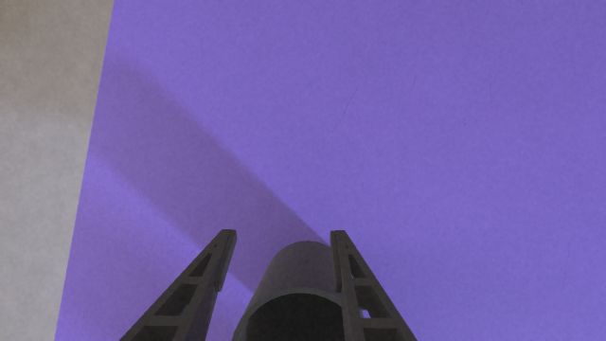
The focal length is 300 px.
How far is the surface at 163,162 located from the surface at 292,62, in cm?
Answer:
~14cm
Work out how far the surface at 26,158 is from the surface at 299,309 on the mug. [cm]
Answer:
~141cm
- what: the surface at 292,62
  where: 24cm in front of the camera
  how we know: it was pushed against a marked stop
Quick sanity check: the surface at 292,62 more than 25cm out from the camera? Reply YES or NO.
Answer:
NO
